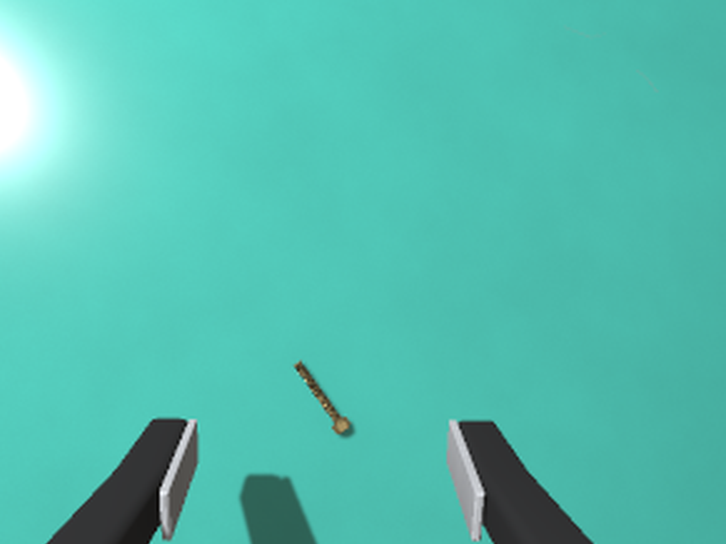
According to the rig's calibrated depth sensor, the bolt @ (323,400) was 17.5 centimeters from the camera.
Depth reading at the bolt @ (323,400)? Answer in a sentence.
The bolt @ (323,400) has a depth from the camera of 17.5 centimeters.
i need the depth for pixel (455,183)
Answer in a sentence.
The distance between the lens and pixel (455,183) is 19.5 centimeters.
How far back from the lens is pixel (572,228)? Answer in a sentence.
The z-distance from the camera to pixel (572,228) is 20.4 centimeters.
